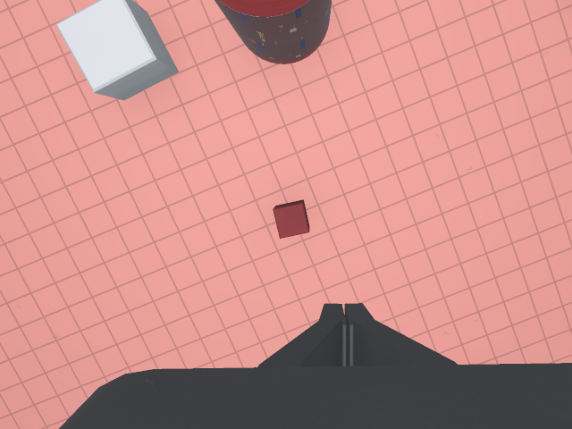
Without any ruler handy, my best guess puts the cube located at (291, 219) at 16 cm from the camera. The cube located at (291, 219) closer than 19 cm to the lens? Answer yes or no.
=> no
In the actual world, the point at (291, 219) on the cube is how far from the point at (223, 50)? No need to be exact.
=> ~13 cm
